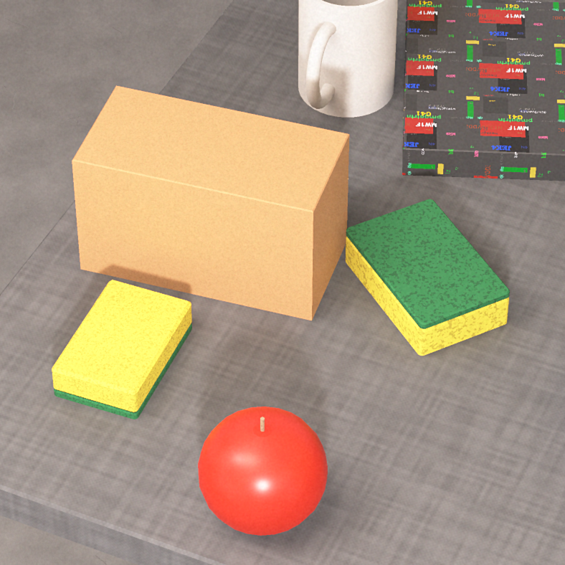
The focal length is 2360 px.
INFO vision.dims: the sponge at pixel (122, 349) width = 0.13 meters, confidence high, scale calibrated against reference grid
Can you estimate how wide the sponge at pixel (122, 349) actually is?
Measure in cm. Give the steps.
Physical size ~ 13.0 cm (given)
So the width is 13.0 cm.
